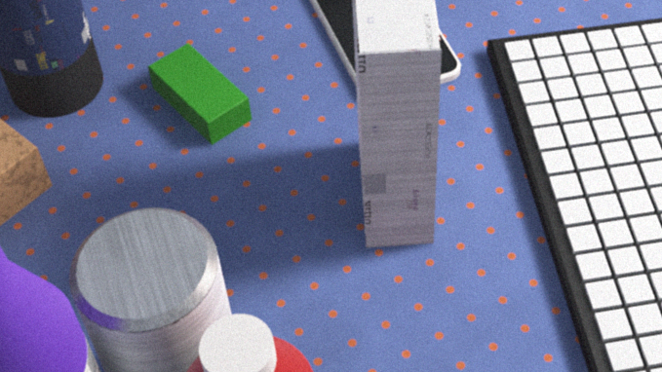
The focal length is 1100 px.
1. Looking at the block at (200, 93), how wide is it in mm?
approx. 36 mm
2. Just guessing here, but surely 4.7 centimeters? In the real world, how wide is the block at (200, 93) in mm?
approx. 36 mm
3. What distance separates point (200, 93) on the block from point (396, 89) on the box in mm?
approx. 197 mm
